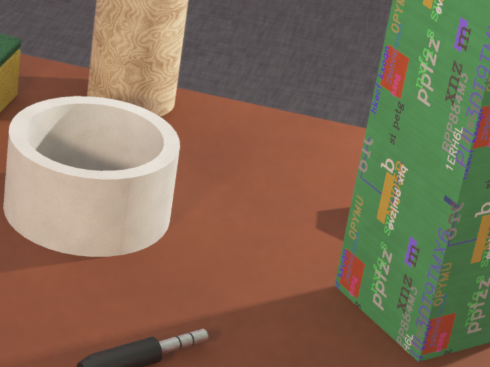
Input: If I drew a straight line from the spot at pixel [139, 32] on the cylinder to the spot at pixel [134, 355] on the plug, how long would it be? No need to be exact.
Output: 0.26 m.
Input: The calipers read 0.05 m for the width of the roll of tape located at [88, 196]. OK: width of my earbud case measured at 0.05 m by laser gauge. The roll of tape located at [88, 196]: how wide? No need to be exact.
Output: 0.05 m.
